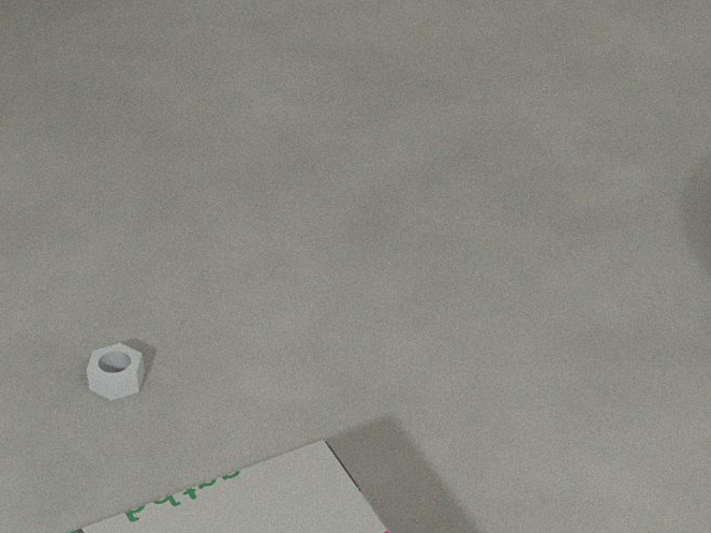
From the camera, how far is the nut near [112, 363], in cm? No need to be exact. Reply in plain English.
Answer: Its depth is about 54 cm.
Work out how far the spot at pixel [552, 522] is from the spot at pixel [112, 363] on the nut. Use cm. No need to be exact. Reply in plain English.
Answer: Approximately 15 cm.
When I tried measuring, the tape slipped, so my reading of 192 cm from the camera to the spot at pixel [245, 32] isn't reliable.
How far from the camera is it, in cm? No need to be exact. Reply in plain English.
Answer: Close to 70 cm.
